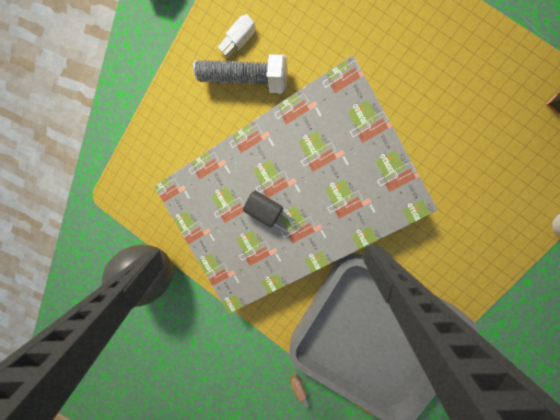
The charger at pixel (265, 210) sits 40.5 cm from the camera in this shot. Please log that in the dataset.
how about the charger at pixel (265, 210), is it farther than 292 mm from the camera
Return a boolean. True
